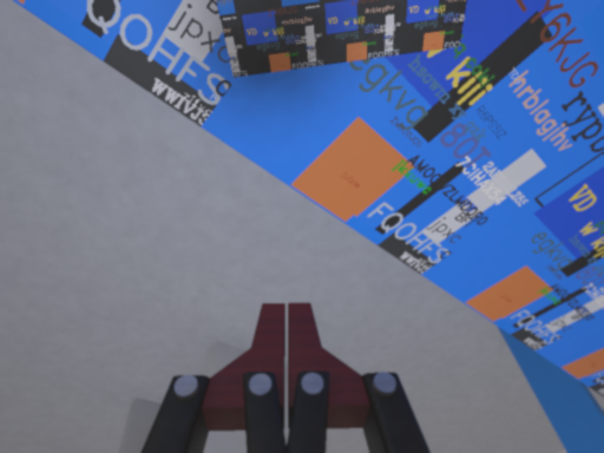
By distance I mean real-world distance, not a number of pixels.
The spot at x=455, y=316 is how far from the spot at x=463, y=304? Roughly 9.9 centimeters.
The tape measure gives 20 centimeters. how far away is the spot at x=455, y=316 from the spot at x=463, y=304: 20 centimeters.
